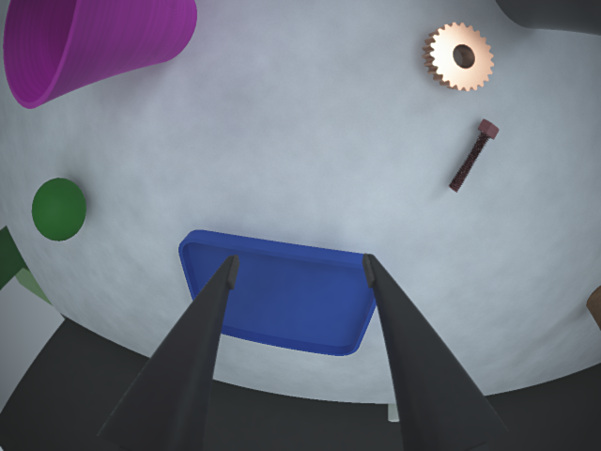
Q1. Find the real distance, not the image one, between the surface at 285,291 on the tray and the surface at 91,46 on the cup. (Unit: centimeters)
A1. around 22.1 centimetres

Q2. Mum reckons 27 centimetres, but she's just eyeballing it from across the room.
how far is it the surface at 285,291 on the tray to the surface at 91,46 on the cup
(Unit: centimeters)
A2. around 22.1 centimetres

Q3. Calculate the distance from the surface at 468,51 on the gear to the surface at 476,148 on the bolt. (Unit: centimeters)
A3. around 6 centimetres

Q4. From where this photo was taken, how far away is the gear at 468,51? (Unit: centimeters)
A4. around 10 centimetres

